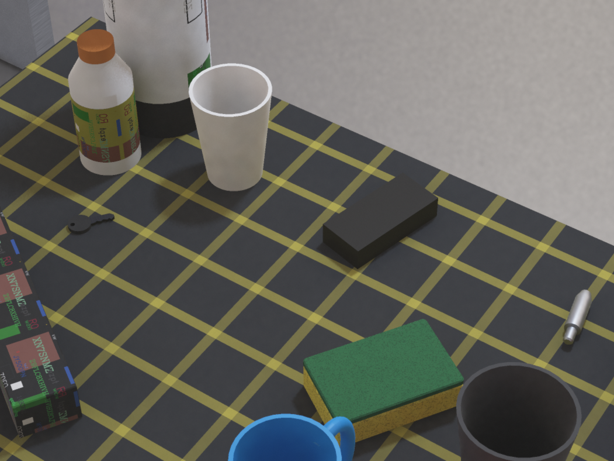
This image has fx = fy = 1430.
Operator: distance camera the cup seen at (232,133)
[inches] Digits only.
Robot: 46
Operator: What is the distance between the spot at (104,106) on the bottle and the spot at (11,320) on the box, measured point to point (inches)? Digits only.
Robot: 8.3
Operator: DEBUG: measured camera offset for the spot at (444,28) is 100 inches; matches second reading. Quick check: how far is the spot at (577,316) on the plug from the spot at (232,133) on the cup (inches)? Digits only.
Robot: 13.1
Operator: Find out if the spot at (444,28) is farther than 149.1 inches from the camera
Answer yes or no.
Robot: no
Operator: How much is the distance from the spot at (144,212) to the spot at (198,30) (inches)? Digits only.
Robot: 6.8
